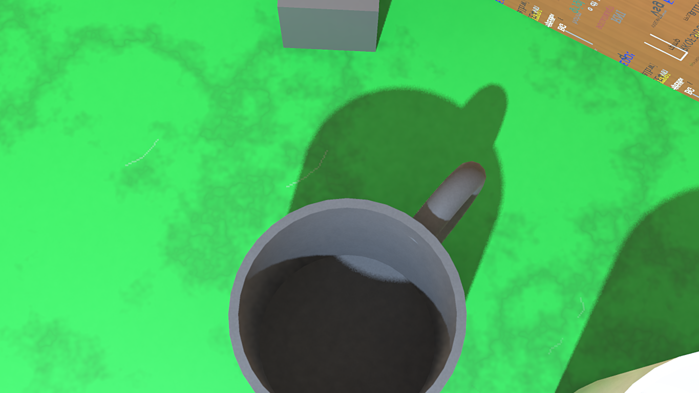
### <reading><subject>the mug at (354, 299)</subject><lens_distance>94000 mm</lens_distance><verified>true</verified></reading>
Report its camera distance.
That 94000 mm doesn't fit this picture. I'd estimate 370 mm.

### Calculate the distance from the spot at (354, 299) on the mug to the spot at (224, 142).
82 mm.

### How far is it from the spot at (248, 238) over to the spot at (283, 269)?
34 mm.

